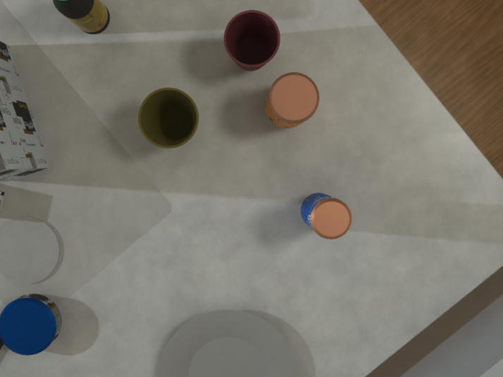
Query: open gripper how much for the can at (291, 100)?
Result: about 6.5 centimeters
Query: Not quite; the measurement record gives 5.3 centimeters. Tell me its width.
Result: 5.3 centimeters
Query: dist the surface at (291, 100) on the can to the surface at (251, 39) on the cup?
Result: about 13.2 centimeters
